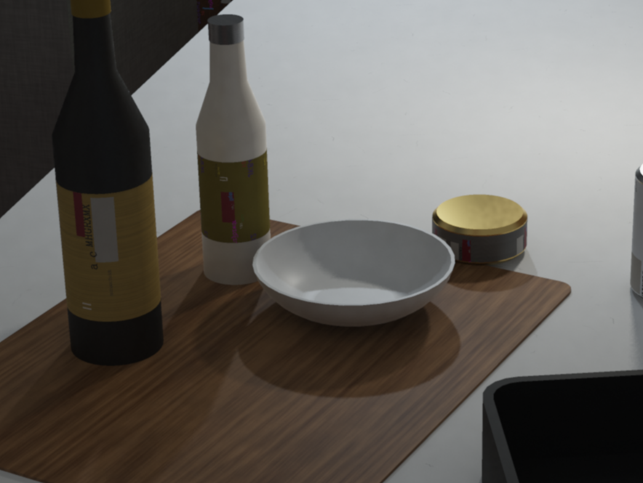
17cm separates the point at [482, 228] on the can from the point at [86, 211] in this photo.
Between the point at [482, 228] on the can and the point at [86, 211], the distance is 17cm.
